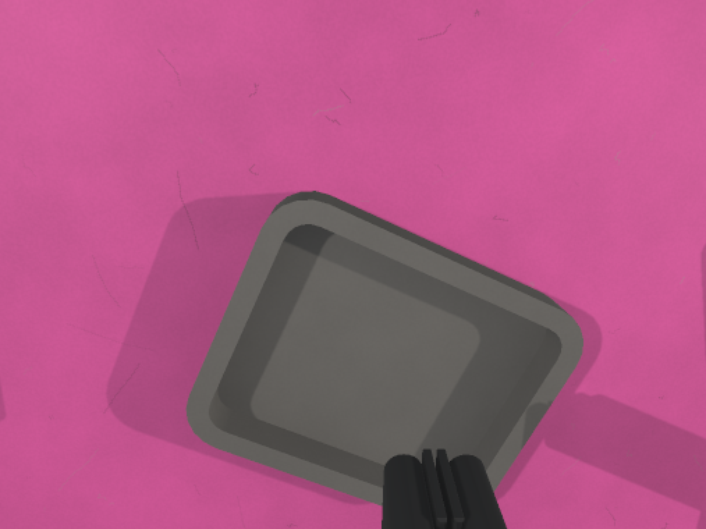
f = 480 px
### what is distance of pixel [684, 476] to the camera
16.8 centimetres, roughly.

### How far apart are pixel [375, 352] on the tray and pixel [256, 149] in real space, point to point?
Roughly 6.8 centimetres in a straight line.

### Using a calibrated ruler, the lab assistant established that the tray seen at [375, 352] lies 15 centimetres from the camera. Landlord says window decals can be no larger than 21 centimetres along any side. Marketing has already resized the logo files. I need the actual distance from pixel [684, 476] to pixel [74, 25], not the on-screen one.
It comes to 23.9 centimetres.

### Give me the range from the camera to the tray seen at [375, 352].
Depth: 15 centimetres.

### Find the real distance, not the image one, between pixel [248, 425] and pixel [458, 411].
I get 6.7 centimetres.

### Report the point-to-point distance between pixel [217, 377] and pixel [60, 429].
6.2 centimetres

